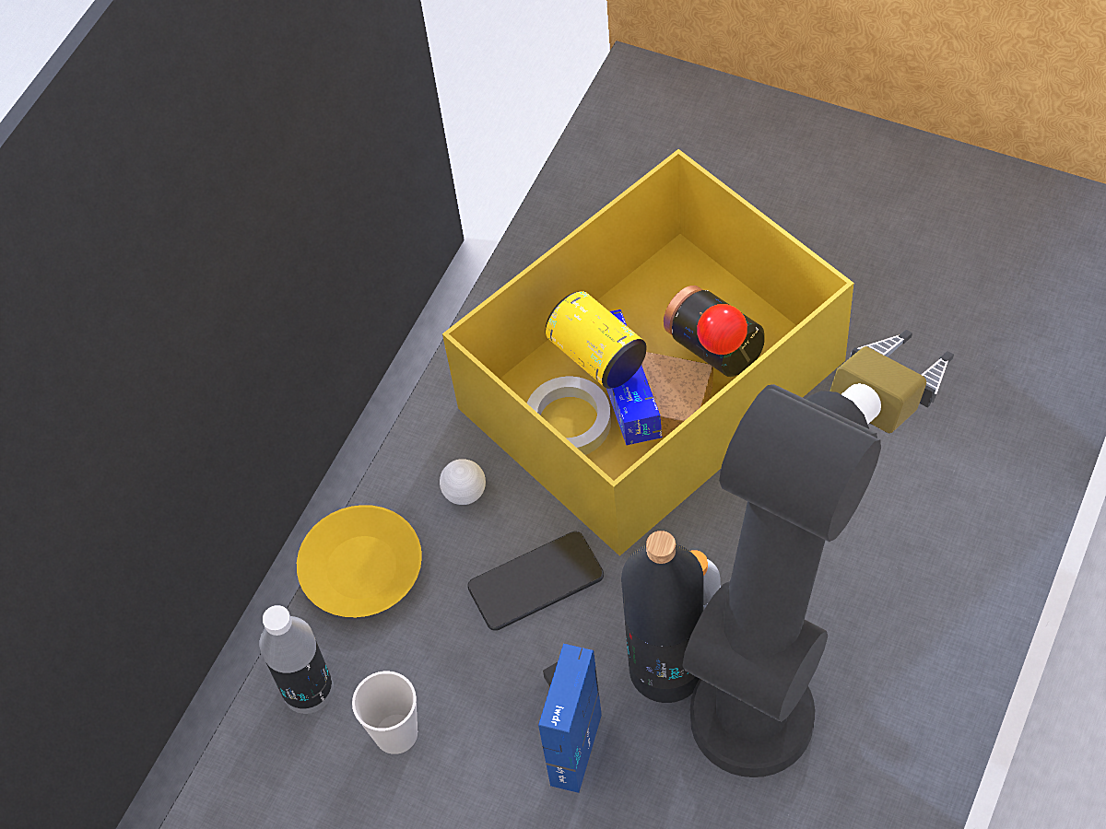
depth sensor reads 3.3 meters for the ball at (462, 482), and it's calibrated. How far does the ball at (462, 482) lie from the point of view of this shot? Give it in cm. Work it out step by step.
Distance = 330.0 cm (your figure)
So the depth is 330.0 cm.
